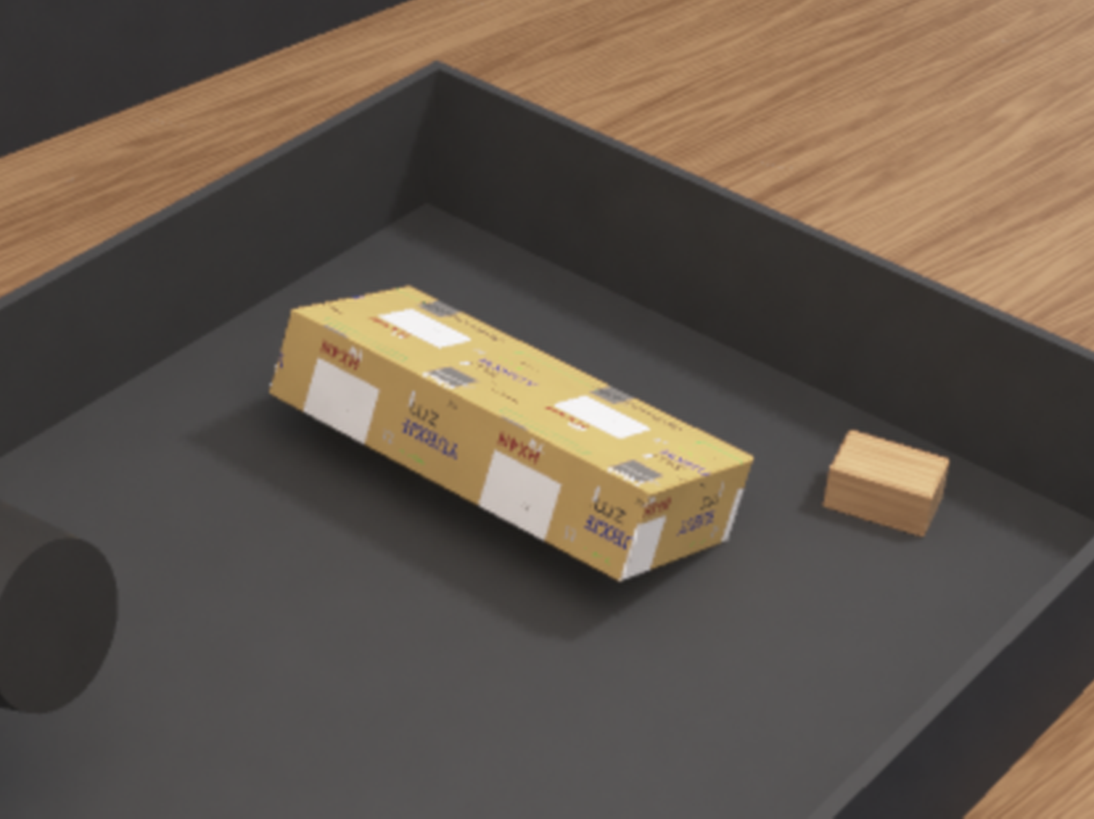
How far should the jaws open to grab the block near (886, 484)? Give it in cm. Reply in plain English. 4.5cm, roughly.
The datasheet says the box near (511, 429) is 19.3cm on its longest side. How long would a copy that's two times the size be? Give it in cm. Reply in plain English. It works out to 38.6cm.
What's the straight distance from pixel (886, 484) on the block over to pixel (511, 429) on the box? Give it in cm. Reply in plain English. Straight line: 16.3cm.
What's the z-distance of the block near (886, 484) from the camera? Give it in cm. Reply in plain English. That's 121.1cm.
